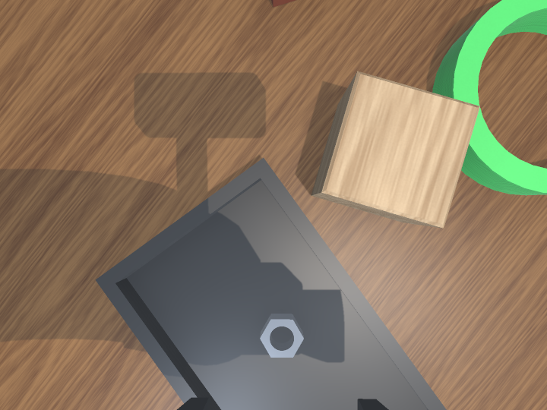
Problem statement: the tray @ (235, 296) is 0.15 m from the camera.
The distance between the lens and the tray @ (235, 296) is 0.15 m.
